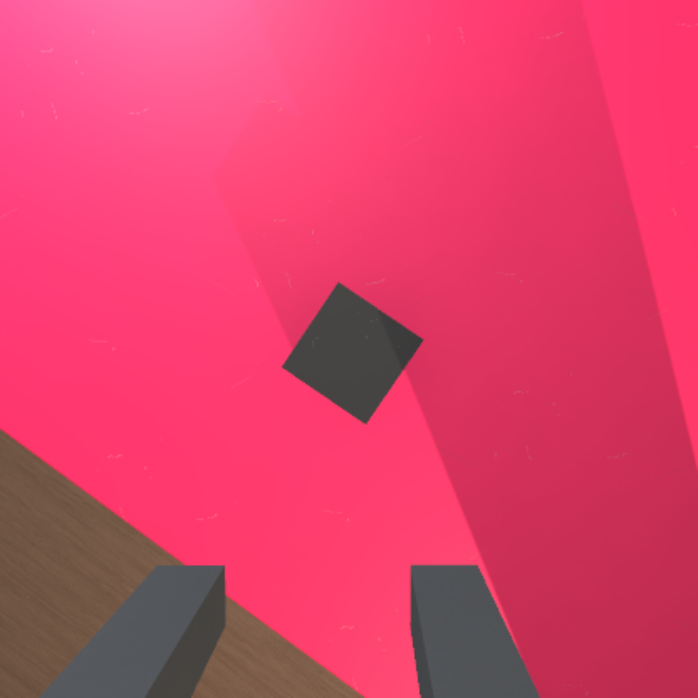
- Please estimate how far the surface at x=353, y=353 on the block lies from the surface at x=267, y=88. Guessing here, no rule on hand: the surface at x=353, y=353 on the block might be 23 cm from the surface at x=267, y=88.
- around 17.1 cm
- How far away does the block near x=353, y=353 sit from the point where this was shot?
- around 27.2 cm
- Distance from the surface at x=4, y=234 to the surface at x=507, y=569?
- around 36 cm
